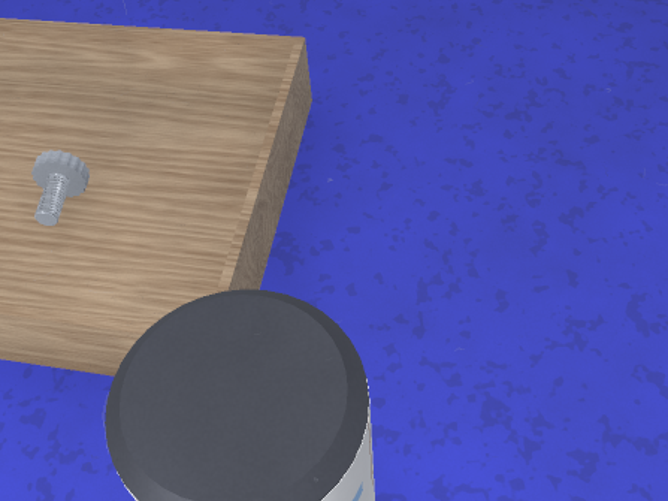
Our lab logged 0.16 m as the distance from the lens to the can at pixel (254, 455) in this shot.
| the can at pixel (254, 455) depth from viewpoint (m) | 0.16 |
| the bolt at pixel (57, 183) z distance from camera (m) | 0.372 |
